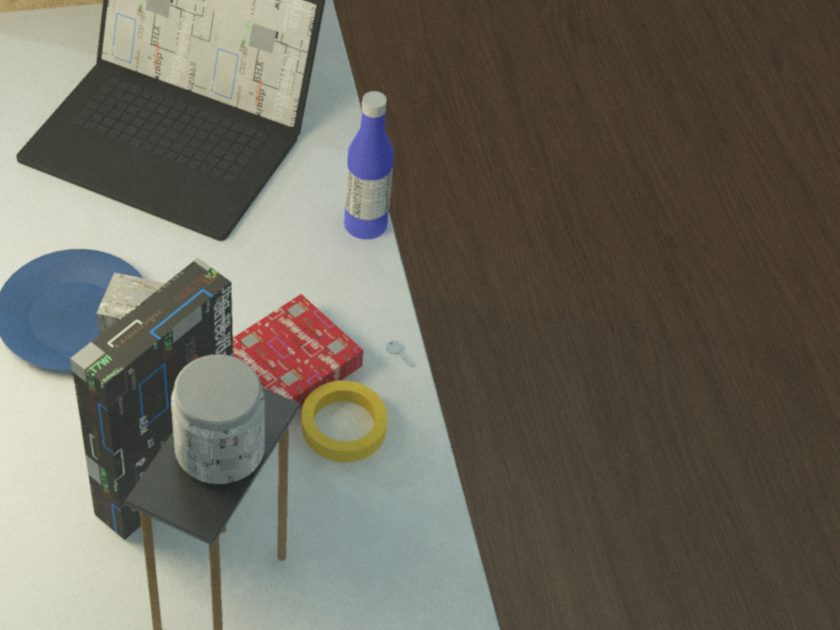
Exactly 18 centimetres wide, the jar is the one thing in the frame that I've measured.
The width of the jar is 18 centimetres.
